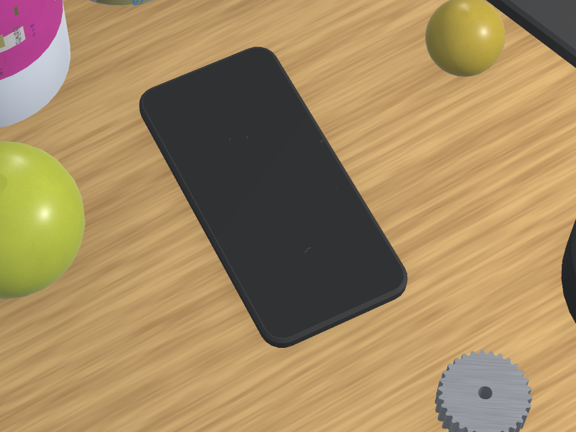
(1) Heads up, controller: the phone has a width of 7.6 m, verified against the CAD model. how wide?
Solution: It looks closer to 7.6 cm, so I'd double-check that 7.6 m.
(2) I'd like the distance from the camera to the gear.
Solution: The gear sits about 71.7 cm away.
